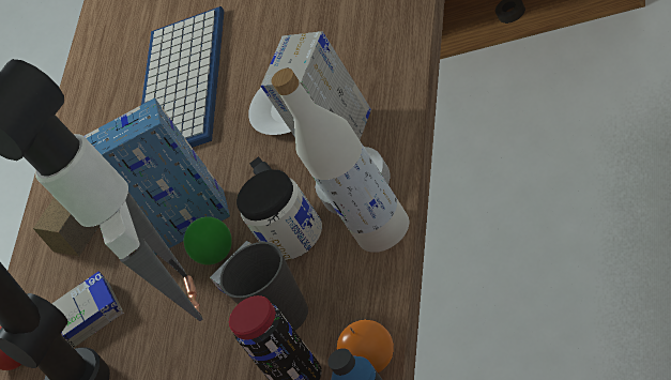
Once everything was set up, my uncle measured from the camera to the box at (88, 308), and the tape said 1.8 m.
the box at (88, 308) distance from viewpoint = 1.8 m
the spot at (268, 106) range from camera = 1.9 m
